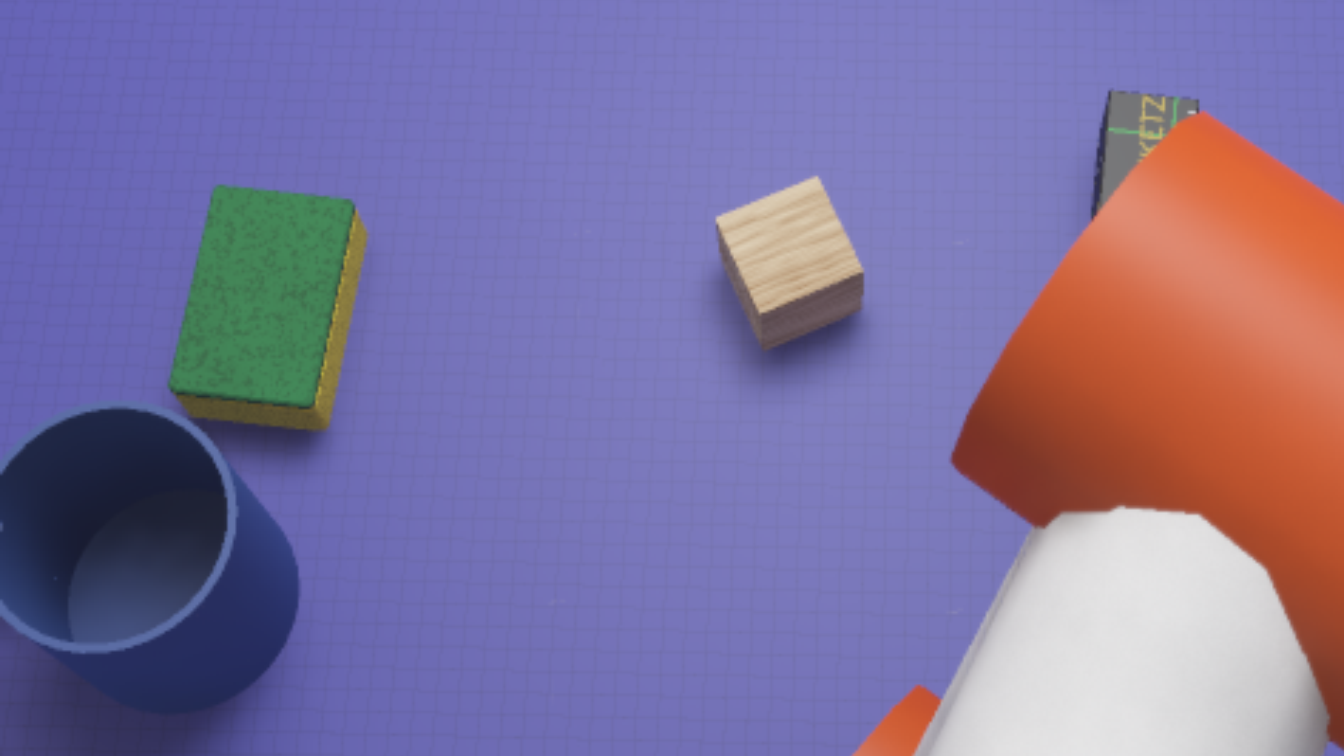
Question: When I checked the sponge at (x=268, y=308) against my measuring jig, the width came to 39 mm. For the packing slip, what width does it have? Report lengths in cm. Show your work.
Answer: True size = 3.9 cm (given)
No estimate is needed, so the answer is 3.9 cm.
